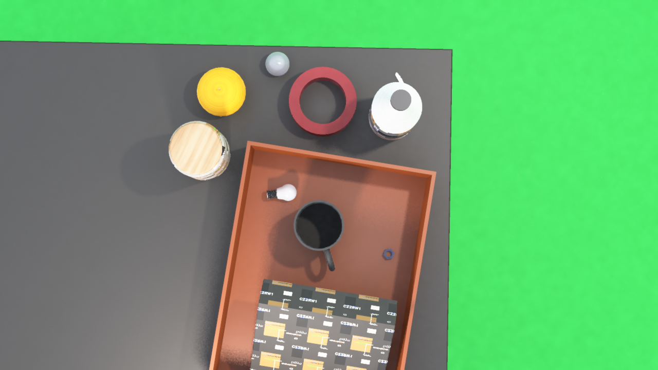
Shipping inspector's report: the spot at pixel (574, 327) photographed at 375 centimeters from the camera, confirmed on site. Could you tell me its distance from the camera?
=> 375 centimeters
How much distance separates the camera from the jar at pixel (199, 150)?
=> 274 centimeters
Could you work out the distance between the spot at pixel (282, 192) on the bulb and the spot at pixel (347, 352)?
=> 37 centimeters
